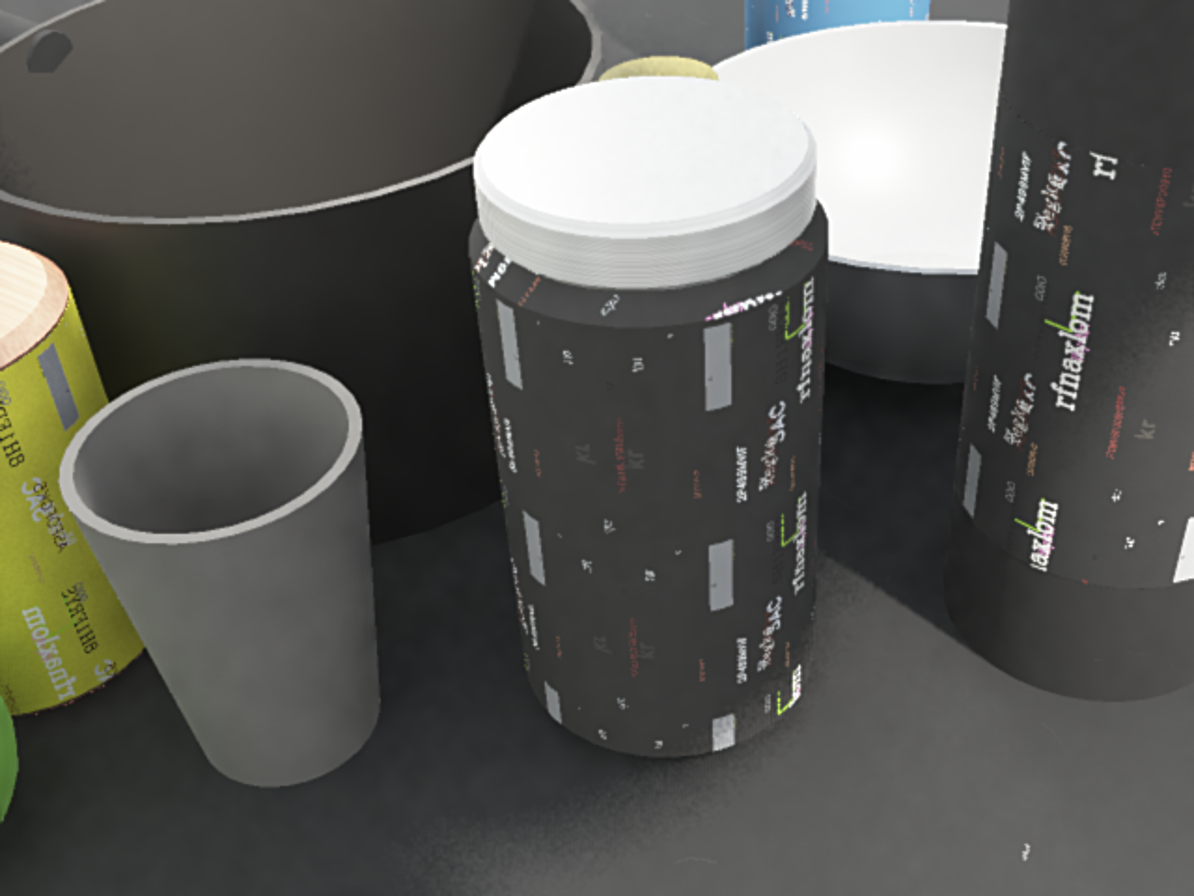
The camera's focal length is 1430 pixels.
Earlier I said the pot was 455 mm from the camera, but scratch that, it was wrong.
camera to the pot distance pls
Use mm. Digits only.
552

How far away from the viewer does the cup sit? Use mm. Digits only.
312

